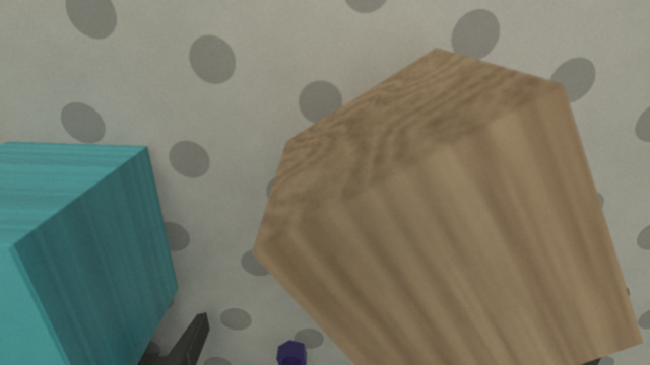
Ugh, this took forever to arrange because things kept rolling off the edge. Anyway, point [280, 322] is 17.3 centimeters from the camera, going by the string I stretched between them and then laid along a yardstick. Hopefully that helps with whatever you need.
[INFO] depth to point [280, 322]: 17.3 centimeters.
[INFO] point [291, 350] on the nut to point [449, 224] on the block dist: 14.1 centimeters.
